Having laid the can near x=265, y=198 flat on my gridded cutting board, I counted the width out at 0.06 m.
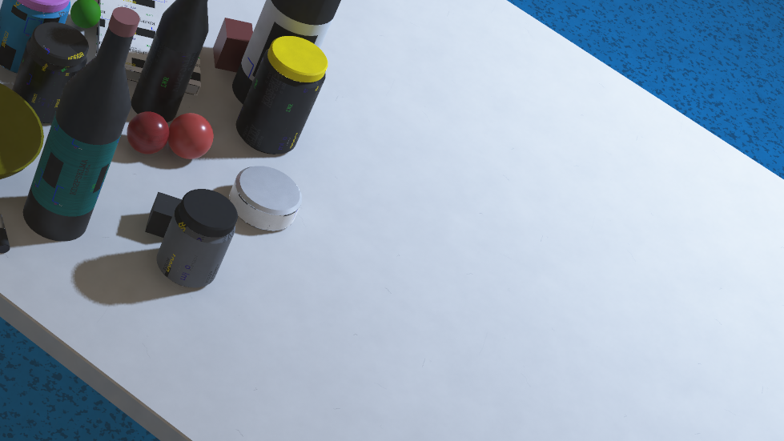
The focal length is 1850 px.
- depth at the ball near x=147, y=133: 1.61 m
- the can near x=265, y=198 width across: 0.06 m
